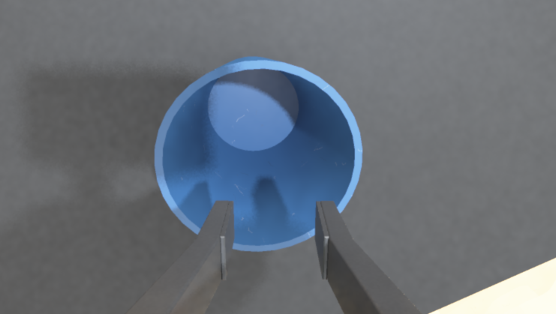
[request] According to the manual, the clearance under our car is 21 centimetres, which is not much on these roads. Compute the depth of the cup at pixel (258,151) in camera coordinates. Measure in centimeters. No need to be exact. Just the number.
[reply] 25
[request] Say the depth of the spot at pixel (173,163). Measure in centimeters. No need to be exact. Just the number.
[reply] 18
